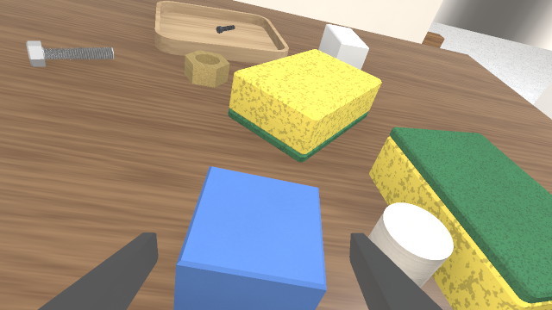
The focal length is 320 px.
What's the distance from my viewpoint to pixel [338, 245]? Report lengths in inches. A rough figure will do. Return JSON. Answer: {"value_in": 7}
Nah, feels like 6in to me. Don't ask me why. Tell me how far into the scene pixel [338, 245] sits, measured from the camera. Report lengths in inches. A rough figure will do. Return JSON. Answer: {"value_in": 7}
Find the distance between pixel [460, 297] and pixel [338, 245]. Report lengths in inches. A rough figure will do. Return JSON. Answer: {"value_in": 2}
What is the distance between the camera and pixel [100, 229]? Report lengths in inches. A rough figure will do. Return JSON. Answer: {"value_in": 6}
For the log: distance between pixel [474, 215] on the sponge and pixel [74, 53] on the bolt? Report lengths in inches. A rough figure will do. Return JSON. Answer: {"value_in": 11}
